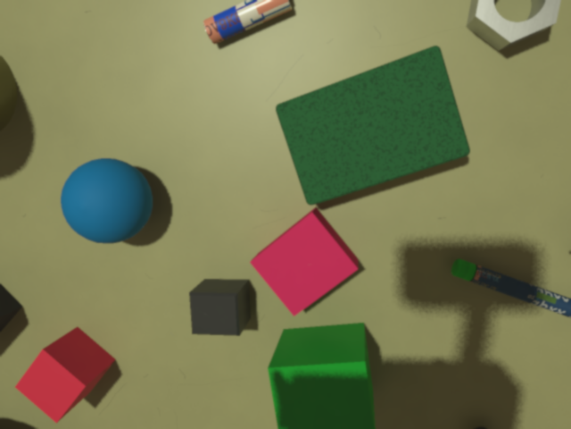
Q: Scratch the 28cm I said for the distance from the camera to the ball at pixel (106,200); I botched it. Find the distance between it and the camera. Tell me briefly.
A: 24cm, roughly.
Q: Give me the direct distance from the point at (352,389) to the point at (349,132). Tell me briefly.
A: Approximately 14cm.
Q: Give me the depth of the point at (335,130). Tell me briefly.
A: Approximately 24cm.
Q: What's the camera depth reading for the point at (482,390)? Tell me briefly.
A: Somewhere near 28cm.
